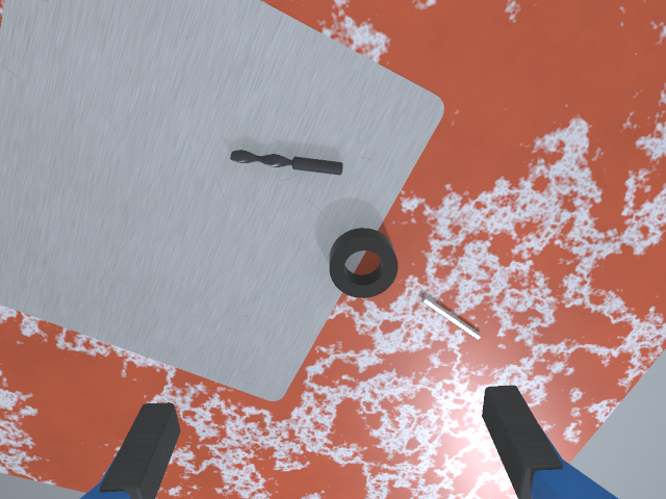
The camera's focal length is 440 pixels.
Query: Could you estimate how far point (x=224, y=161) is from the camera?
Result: ~34 centimeters.
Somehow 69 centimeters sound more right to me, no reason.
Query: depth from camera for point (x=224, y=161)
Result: ~34 centimeters.
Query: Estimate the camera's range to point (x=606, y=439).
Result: ~173 centimeters.
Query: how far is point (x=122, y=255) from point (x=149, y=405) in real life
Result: ~28 centimeters.
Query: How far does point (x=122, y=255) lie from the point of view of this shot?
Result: ~38 centimeters.
